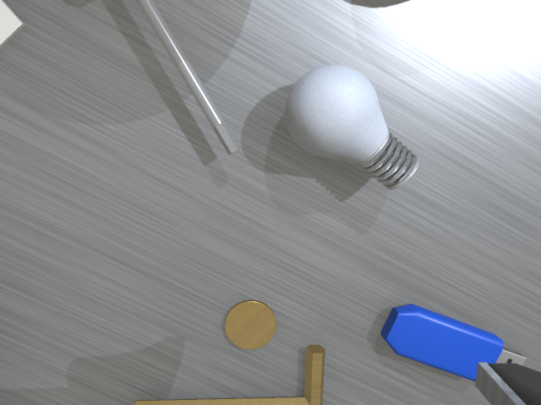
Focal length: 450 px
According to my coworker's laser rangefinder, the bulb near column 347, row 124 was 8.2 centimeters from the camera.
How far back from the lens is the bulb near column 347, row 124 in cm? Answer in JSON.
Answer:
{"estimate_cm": 8.2}
